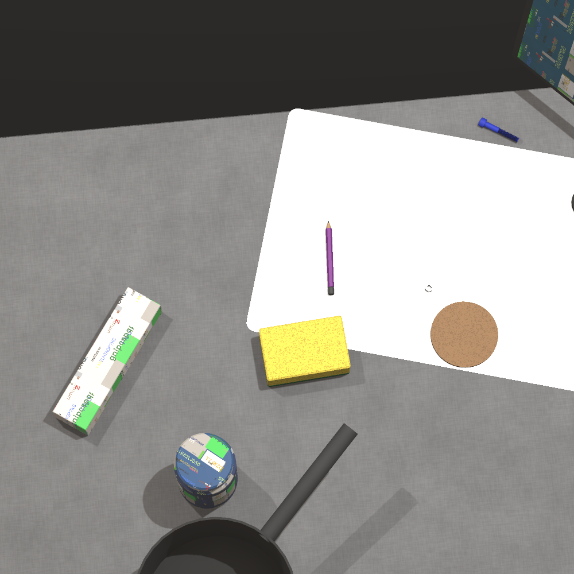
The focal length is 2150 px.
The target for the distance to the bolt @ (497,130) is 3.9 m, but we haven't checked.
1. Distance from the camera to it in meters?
Around 2.88 m.
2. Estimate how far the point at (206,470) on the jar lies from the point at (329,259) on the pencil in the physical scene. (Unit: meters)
Around 0.36 m.
